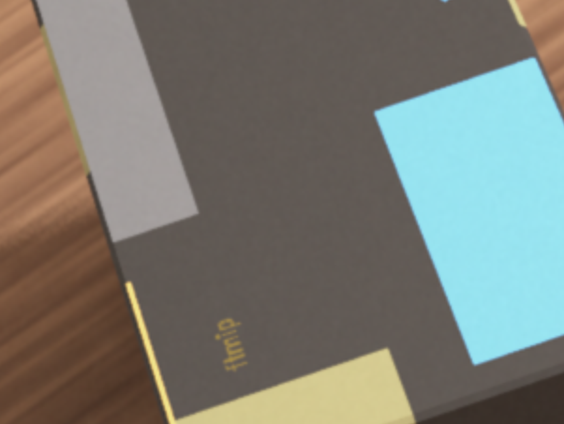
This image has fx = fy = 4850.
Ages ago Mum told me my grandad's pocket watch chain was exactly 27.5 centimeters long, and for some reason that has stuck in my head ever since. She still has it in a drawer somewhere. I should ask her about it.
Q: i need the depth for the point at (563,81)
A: 74.8 centimeters
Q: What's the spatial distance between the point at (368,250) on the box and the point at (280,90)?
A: 3.6 centimeters
